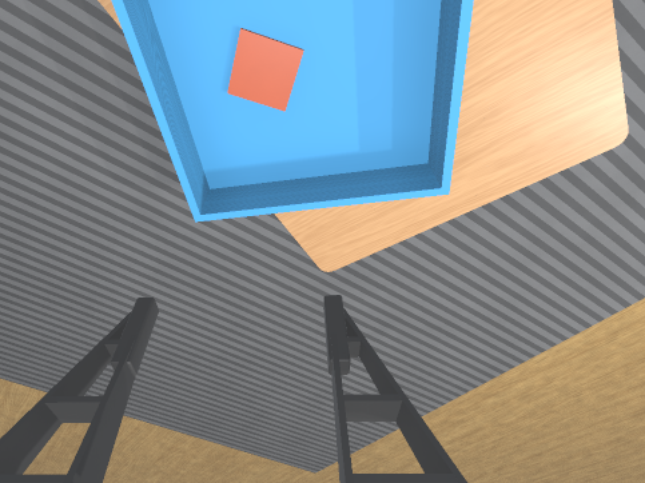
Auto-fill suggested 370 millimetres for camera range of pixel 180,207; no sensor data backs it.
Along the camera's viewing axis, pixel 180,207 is 366 millimetres out.
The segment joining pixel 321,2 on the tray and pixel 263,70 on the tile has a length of 60 millimetres.
